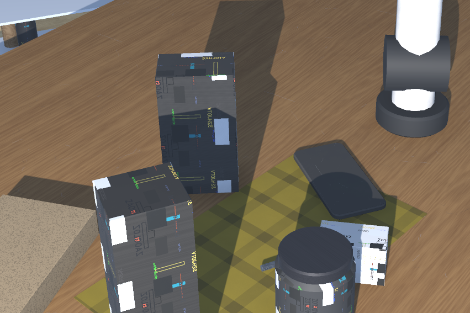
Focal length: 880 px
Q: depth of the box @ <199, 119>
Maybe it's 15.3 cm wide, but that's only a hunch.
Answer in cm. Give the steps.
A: True span ≈ 9.8 cm
Opposite edges: (159, 124), (235, 121)
Span in pixels = √((235 − 159)² + (124 − 121)²) = 76 px
Depth = focal length × true span ÷ span in pixels = 880 × 9.8 ÷ 76 = 113.5 cm
